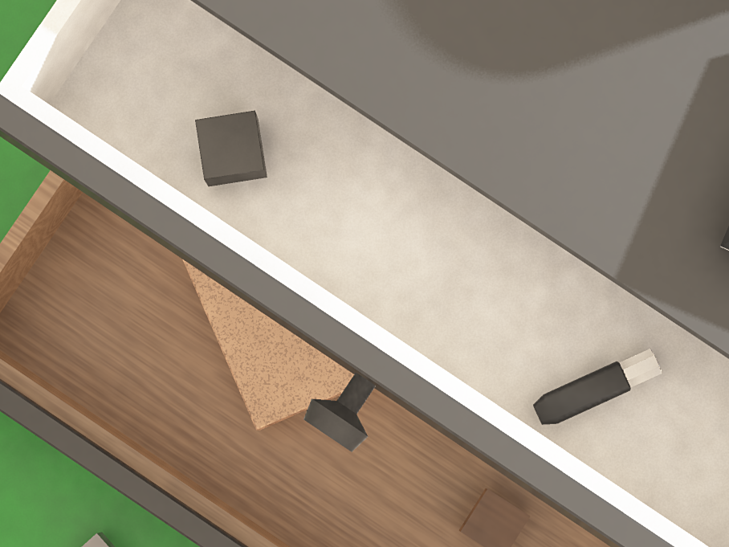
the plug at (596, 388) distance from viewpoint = 992 millimetres.
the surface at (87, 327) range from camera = 1205 millimetres.
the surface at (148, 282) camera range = 1206 millimetres.
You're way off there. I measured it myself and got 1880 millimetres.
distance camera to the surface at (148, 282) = 1880 millimetres.
